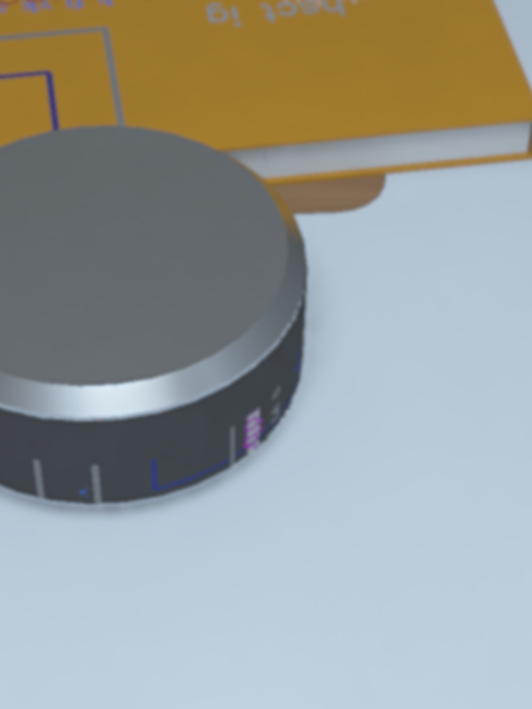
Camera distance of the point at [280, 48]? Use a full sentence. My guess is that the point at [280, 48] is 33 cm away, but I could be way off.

In camera coordinates, the point at [280, 48] has a depth of 42 cm.

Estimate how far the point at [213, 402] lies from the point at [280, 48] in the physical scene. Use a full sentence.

Between the point at [280, 48] and the point at [213, 402], the distance is 13 cm.

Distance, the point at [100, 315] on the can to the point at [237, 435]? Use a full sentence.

In the real scene, the point at [100, 315] on the can and the point at [237, 435] are separated by 4 cm, point to point.

